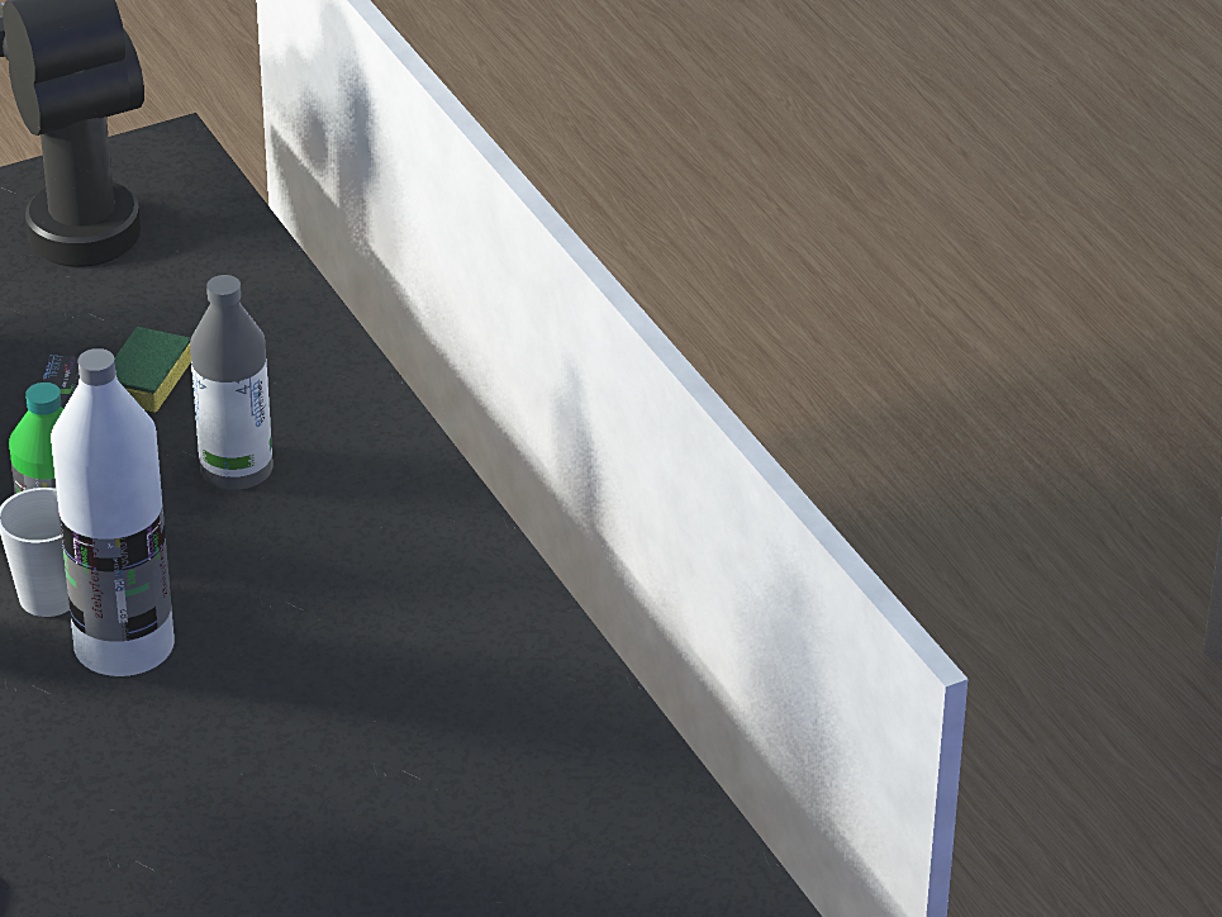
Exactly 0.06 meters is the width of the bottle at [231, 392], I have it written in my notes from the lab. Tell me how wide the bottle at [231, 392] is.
You said it's 0.06 meters.

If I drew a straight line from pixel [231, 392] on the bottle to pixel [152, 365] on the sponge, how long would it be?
It comes to 0.18 meters.

